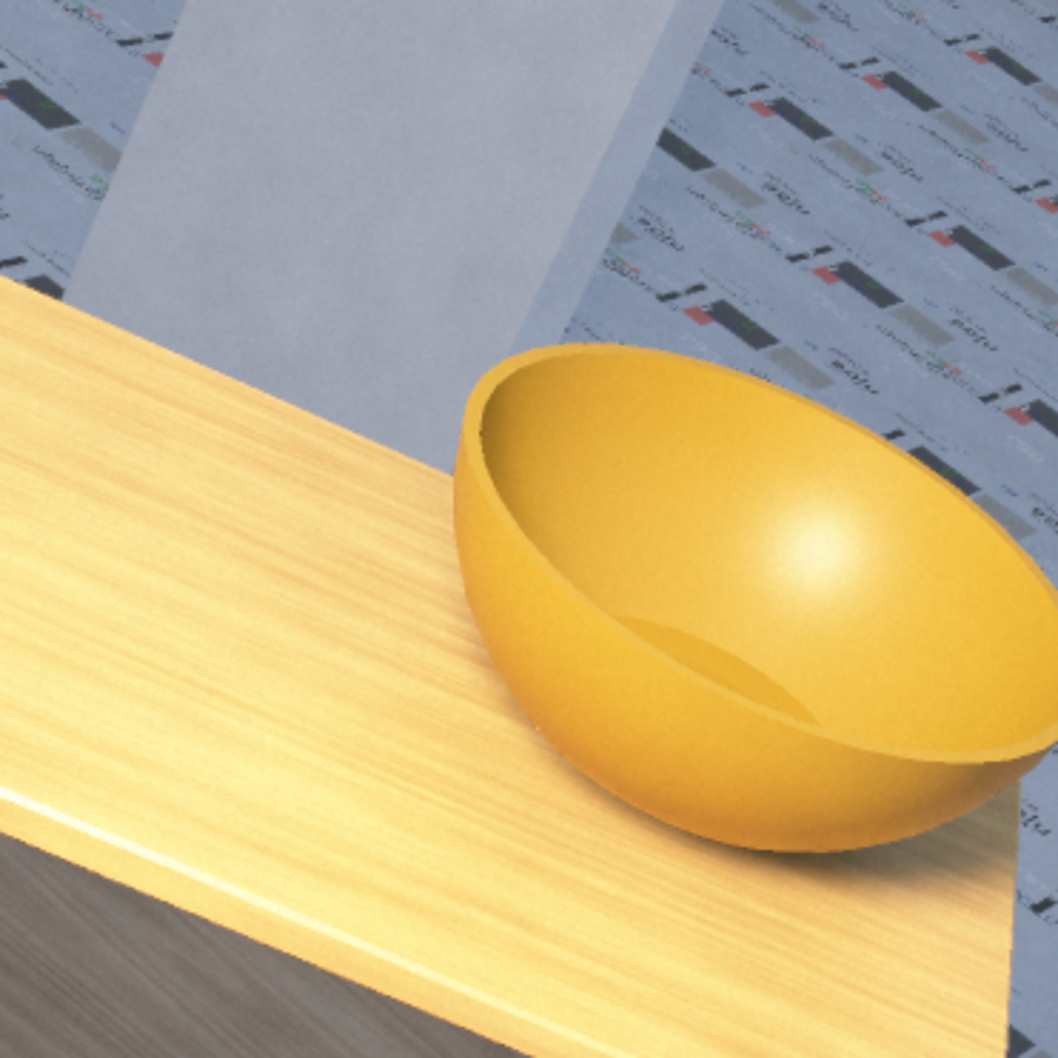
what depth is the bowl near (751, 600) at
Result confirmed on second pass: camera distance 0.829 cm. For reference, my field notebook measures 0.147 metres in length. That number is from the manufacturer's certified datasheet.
That 0.829 cm doesn't fit this picture. I'd estimate 0.829 metres.
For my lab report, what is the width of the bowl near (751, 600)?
0.111 metres
